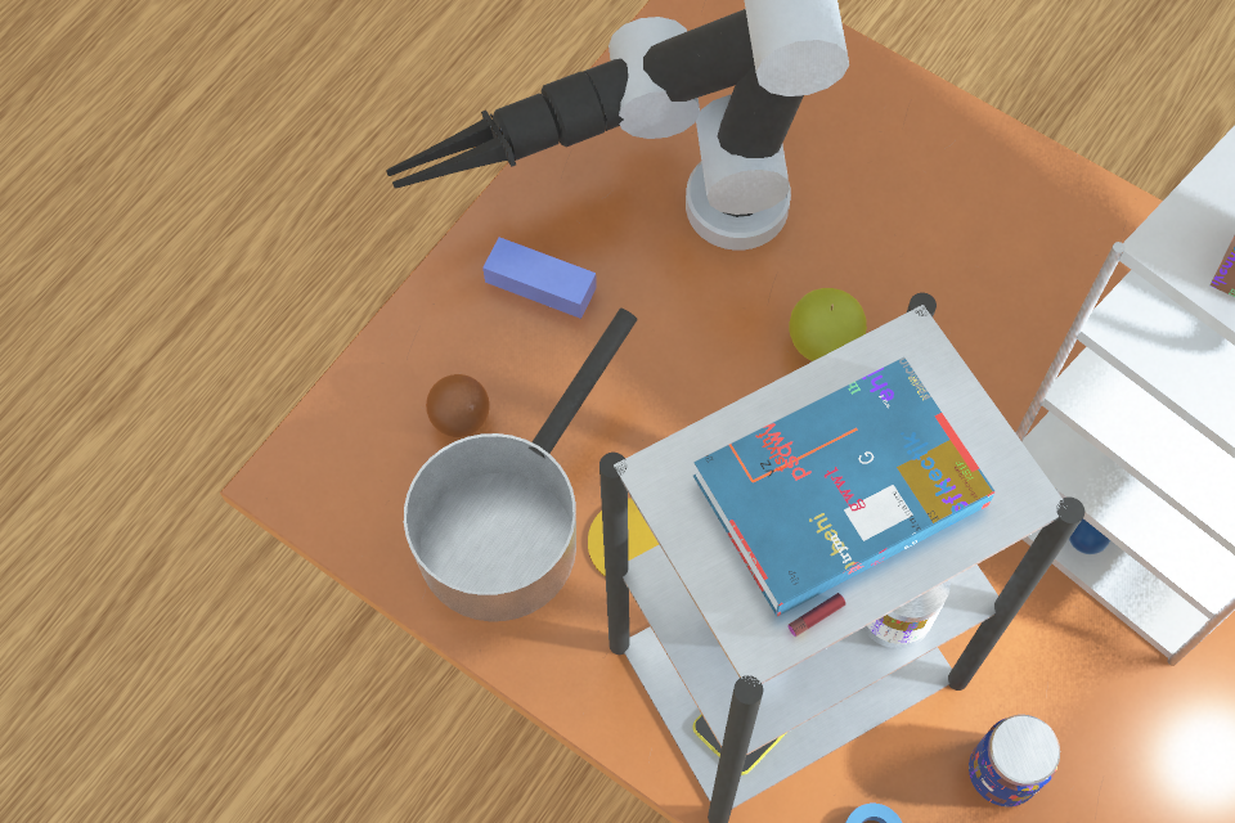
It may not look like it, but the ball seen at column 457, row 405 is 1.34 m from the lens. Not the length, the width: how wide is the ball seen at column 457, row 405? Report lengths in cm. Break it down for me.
Distance ~ 134.0 cm (from the question)
Edge pixels: (426, 405), (489, 405)
Apparent size = 489 - 426 = 63 px
Focal length ~ 1670 px
True size = distance * apparent size / focal length = 134.0 * 63 / 1670 = 5.1 cm
